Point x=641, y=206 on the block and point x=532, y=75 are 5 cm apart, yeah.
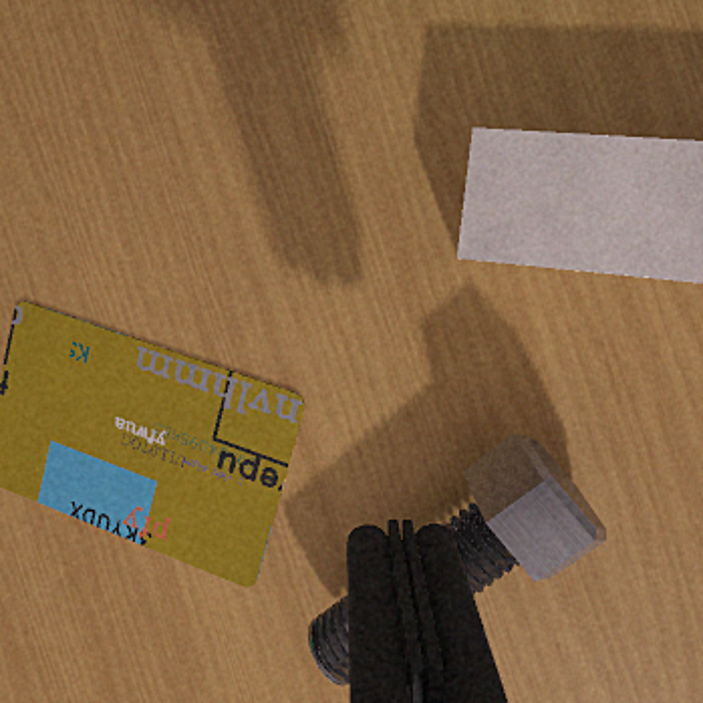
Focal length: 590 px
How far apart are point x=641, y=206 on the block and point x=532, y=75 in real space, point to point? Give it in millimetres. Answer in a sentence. The answer is 50 millimetres.
